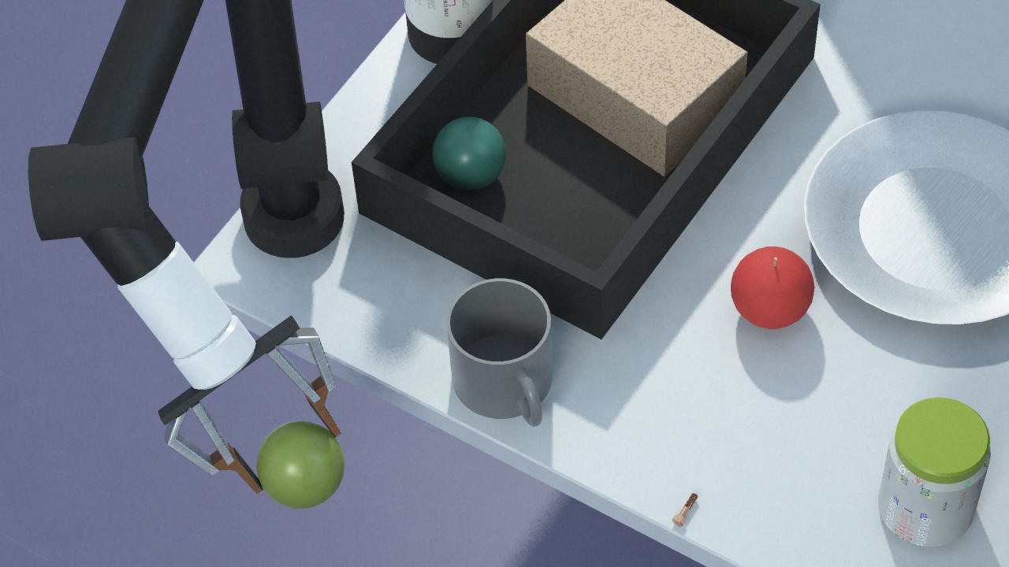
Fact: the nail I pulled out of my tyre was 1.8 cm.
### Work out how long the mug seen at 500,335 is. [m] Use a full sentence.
The true length of the mug seen at 500,335, not its pixel size, is 0.12 m.

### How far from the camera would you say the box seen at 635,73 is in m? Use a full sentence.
Along the camera's viewing axis, the box seen at 635,73 is 2 m out.

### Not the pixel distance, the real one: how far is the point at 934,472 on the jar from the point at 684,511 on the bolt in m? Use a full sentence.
The 3D distance between the point at 934,472 on the jar and the point at 684,511 on the bolt comes to 0.22 m.

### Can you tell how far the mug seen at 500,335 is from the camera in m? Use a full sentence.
The range from the camera to the mug seen at 500,335 is 1.93 m.

